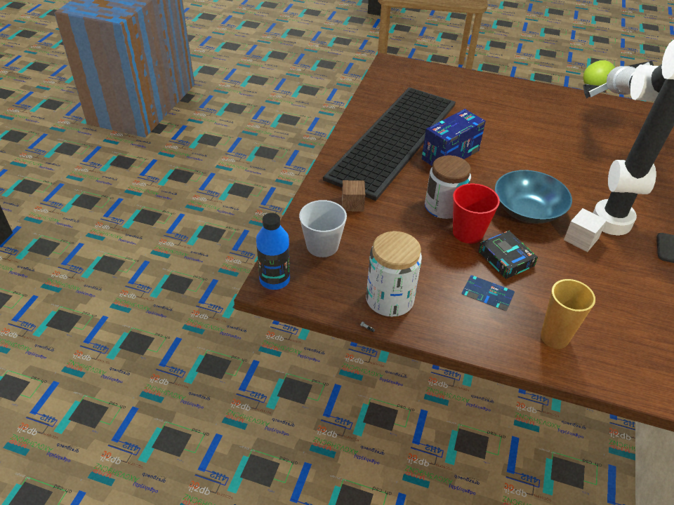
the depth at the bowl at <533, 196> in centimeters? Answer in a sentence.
It's 137.8cm away.
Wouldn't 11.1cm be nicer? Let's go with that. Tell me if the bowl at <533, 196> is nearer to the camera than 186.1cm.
Yes.
